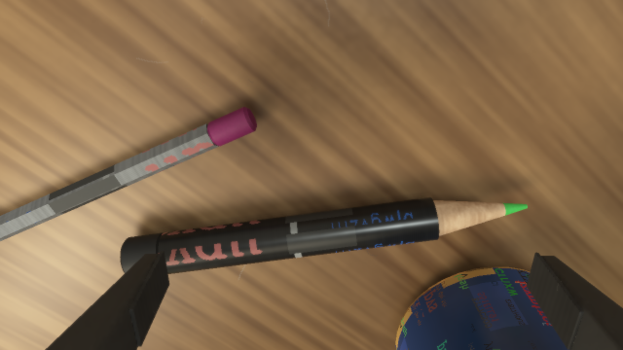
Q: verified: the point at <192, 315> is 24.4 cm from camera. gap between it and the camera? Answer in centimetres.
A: 24.4 cm
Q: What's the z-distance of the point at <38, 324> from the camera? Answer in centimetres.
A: Approximately 24.6 cm
